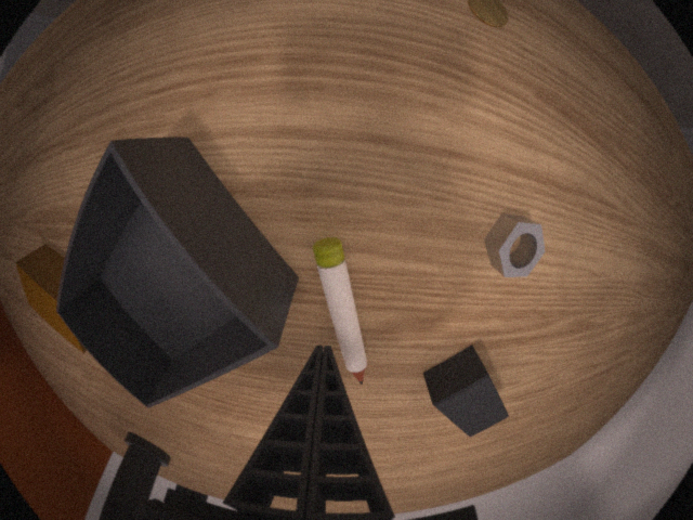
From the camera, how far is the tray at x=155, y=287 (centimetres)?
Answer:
About 10.8 centimeters.
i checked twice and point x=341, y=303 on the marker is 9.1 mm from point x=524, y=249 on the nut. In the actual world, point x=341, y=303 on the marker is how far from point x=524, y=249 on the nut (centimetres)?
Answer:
I think there's been a mix-up: it looks like 9.1 centimeters, not 9.1 mm.
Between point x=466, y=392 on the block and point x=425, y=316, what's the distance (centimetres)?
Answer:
Roughly 5 centimeters in a straight line.
